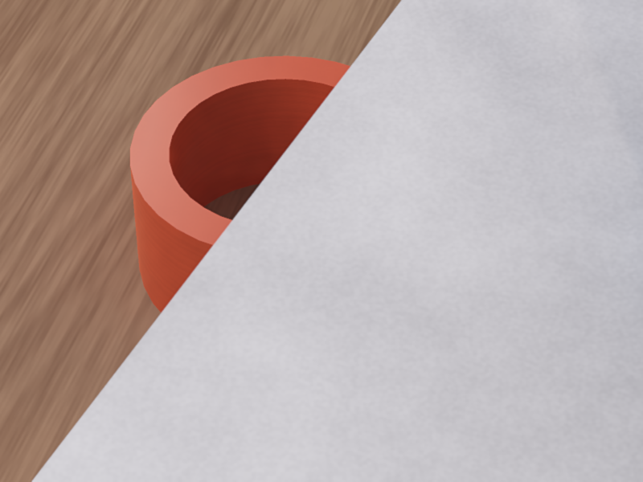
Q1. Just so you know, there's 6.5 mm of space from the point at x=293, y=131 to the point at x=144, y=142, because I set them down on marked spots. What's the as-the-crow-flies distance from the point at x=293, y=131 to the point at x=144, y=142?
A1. That 6.5 mm doesn't fit this picture. I'd estimate 6.5 cm.

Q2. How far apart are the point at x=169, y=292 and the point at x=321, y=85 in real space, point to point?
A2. My estimate is 9.2 cm.

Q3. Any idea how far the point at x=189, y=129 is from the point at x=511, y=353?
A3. 40 cm or so.

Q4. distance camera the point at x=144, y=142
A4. Approximately 64.6 cm.

